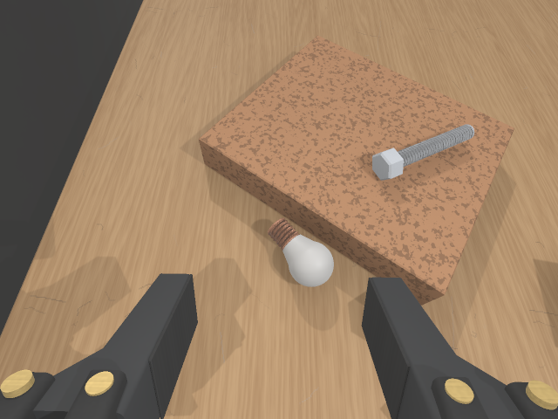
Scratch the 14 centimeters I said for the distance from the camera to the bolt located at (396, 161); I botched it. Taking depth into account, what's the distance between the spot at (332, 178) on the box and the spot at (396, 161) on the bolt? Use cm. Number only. 3.6
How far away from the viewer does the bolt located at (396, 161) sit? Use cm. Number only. 16.7
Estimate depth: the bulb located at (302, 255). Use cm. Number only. 15.8
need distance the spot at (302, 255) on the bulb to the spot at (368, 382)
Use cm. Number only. 7.1
